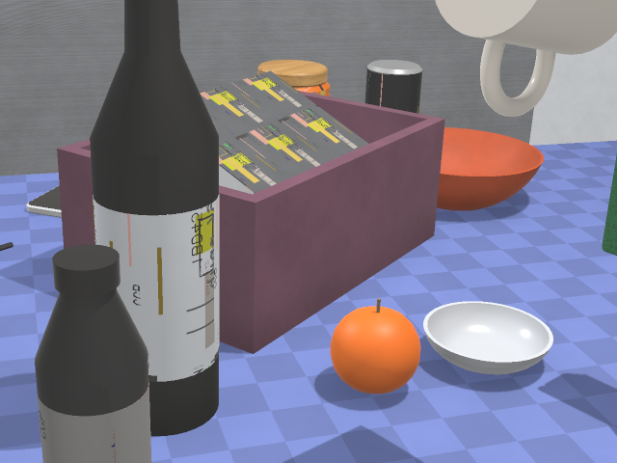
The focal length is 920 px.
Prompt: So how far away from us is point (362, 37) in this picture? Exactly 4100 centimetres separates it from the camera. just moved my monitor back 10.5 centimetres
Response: About 143.4 centimetres, going by the photo. Is 4100 centimetres a typo?

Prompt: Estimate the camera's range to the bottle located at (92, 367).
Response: 41.6 centimetres.

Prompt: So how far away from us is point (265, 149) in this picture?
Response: 76.4 centimetres.

